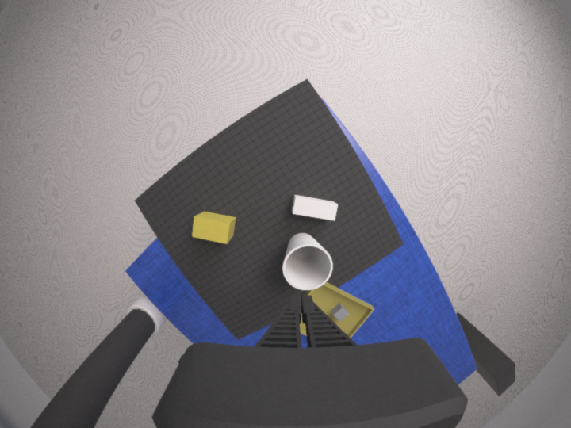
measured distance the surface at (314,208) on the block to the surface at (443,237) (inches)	44.1
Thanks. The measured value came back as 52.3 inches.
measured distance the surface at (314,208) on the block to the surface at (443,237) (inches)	52.3
